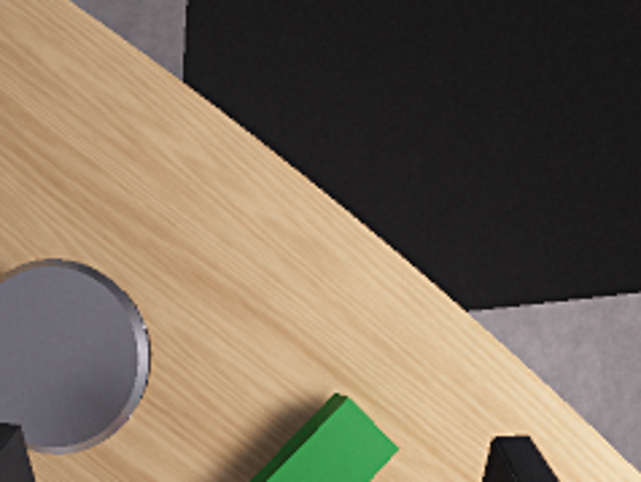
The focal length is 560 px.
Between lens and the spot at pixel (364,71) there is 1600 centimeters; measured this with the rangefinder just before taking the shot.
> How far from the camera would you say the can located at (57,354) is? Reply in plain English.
Roughly 21.1 centimeters from the viewpoint.
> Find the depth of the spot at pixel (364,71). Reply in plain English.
That 1600 centimeters doesn't fit this picture. I'd estimate 74.3 centimeters.
